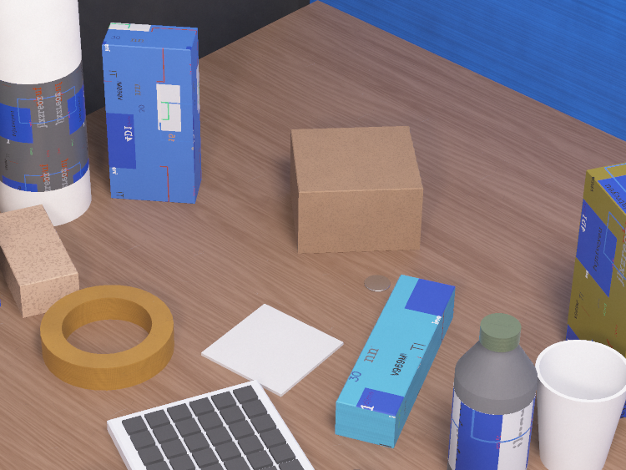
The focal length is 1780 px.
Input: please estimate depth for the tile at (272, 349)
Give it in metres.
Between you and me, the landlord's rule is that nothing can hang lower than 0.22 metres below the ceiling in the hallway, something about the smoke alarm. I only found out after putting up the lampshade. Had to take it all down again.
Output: 1.52
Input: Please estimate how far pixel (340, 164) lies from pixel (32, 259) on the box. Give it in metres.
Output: 0.29
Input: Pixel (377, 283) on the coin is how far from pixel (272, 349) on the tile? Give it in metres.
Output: 0.13
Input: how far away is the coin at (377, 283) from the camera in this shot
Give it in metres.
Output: 1.59
